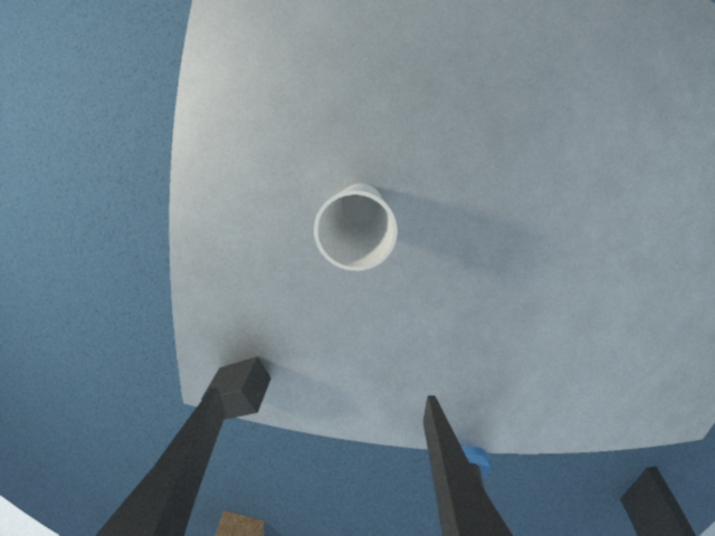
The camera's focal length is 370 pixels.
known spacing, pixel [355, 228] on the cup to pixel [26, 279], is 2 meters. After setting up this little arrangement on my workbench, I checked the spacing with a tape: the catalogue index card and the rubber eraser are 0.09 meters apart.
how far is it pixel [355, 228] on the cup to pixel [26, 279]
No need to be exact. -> 2 meters
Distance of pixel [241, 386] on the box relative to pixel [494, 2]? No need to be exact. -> about 0.61 meters
